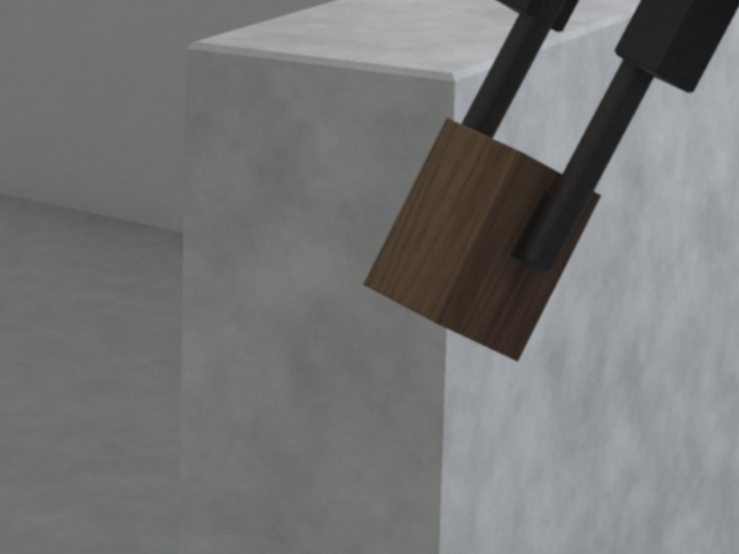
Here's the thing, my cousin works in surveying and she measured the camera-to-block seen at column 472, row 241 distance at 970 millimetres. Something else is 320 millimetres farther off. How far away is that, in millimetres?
That comes to 1290 millimetres.
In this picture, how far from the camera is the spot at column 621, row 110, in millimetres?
That's 972 millimetres.
